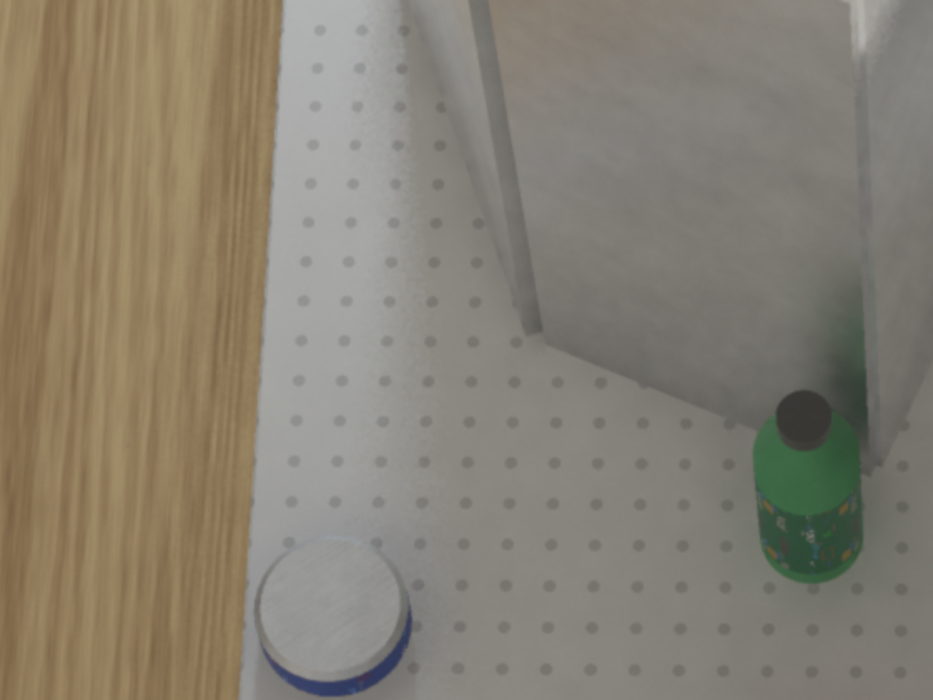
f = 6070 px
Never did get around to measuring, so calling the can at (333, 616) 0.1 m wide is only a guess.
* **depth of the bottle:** 3.25 m
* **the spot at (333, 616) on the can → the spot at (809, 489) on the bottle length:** 0.28 m
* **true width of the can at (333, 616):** 0.09 m
